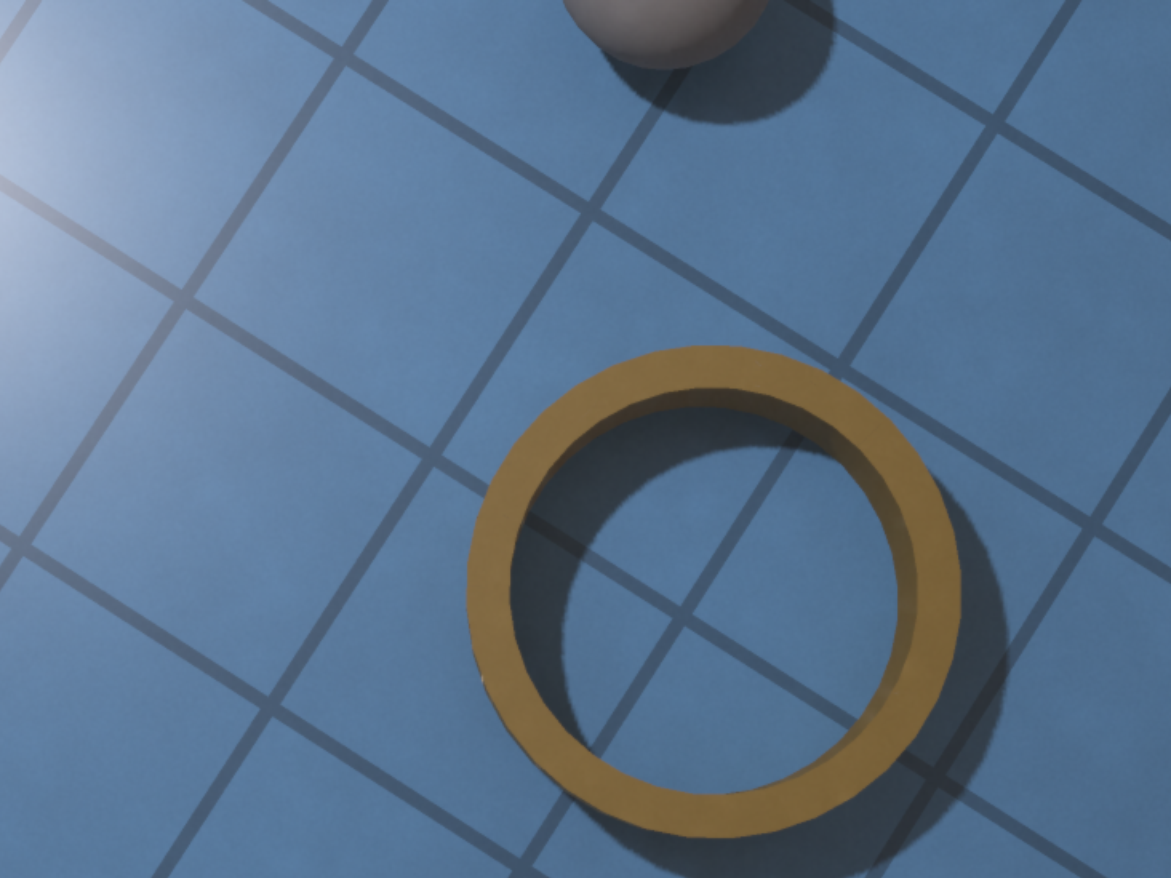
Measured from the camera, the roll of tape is 49.6cm away.
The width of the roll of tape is 9.1cm.
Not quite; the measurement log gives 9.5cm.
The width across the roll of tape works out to 9.5cm.
